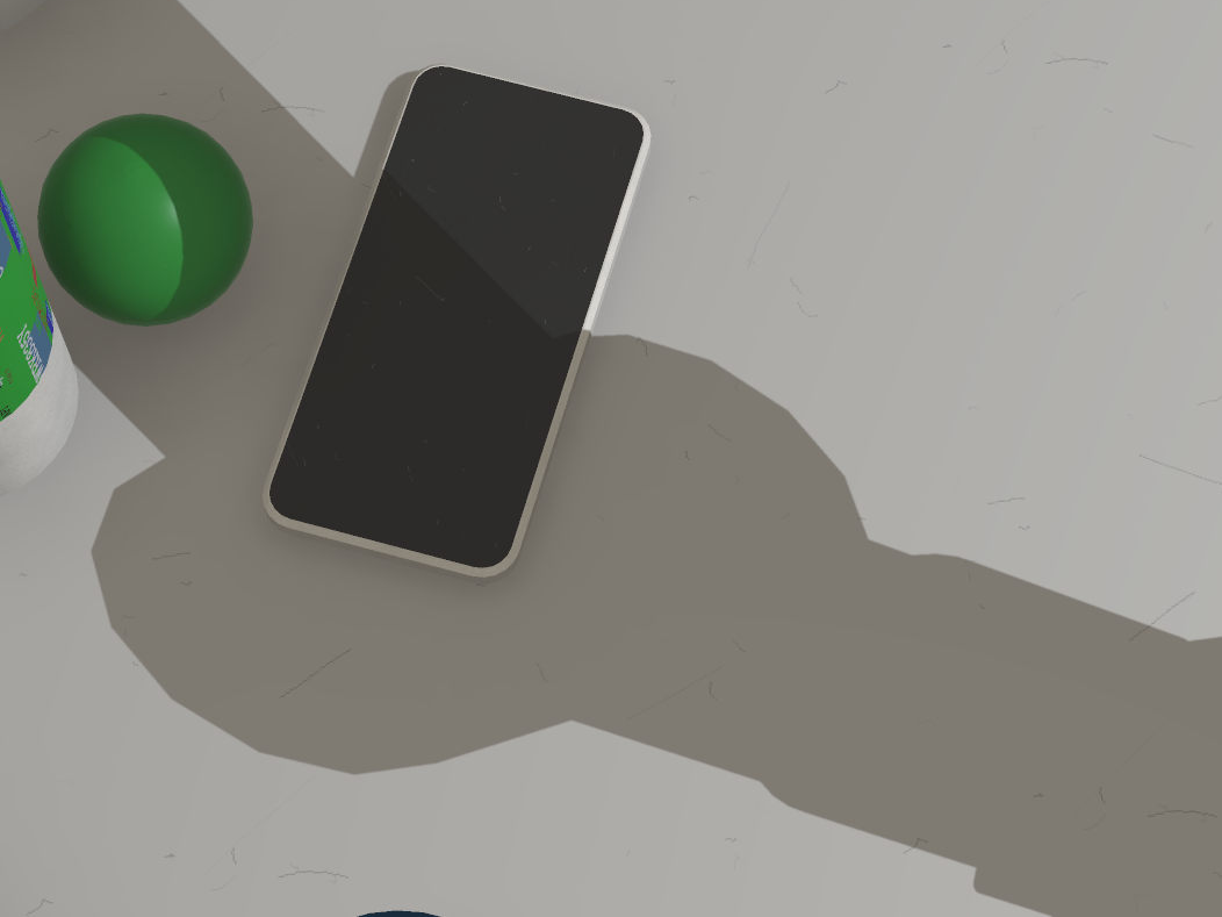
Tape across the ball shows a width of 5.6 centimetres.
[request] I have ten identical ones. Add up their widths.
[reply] 56 centimetres
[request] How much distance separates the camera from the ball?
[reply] 84.5 centimetres
